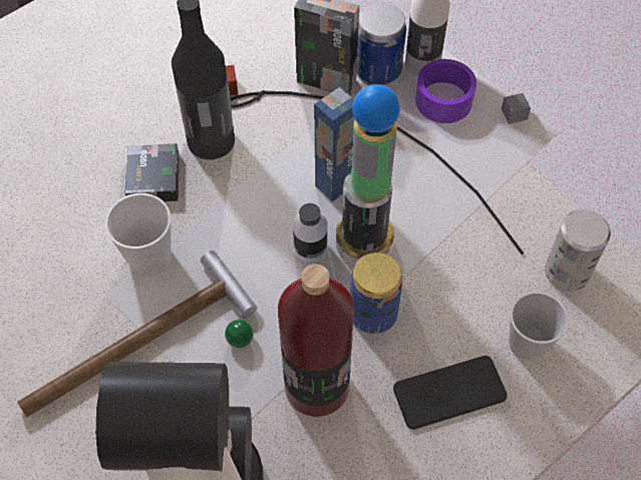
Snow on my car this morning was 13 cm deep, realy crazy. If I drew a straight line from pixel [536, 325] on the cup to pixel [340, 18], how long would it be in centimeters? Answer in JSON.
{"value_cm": 52.9}
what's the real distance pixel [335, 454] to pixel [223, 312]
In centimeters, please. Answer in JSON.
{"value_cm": 26}
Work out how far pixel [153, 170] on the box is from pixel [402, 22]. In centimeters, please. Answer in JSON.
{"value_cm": 44.7}
